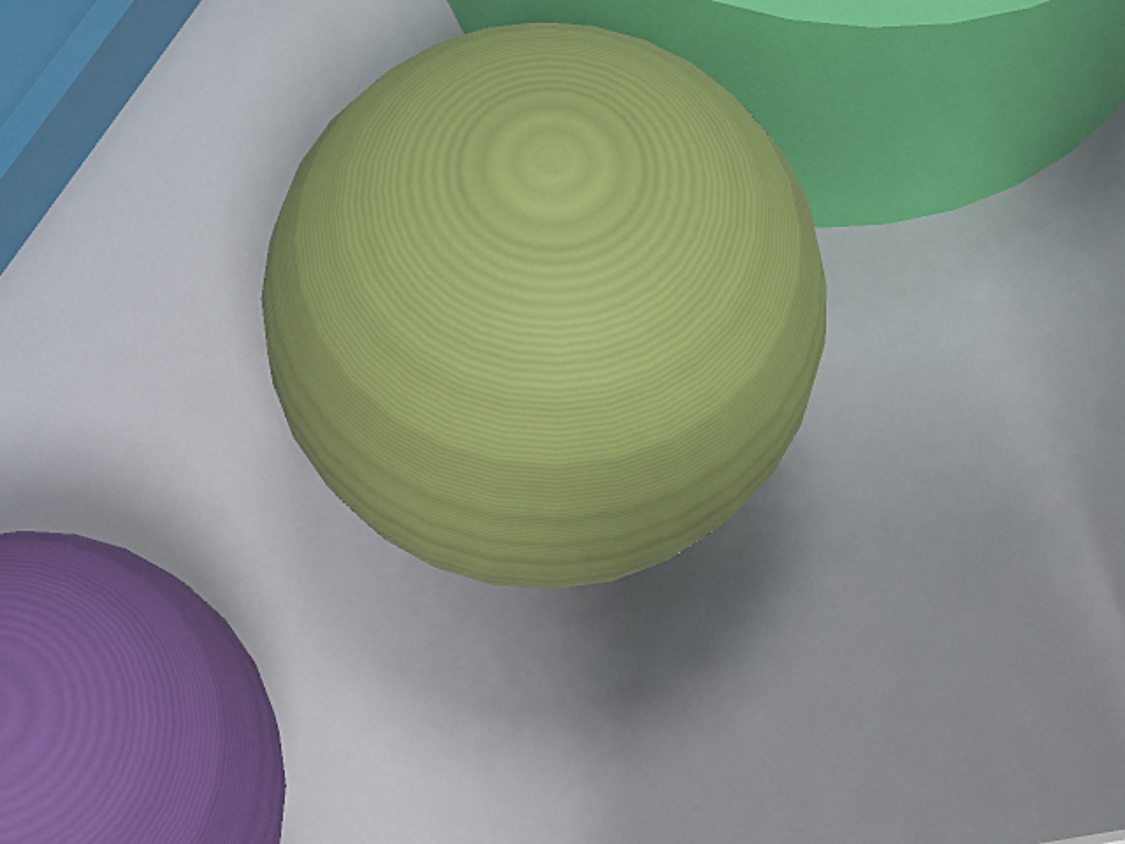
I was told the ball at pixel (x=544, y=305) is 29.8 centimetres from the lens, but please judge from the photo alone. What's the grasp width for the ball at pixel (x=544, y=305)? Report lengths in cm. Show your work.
Distance from the camera ~ 26.3 cm
Endpoints: (345, 503), (743, 105)
Span in the image = sqrt((743 - 345)**2 + (503 - 105)**2) = 563 px
Focal length ~ 2300 px
Physical span = distance from the camera * span in the image / focal length = 26.3 * 563 / 2300 = 6.4 cm
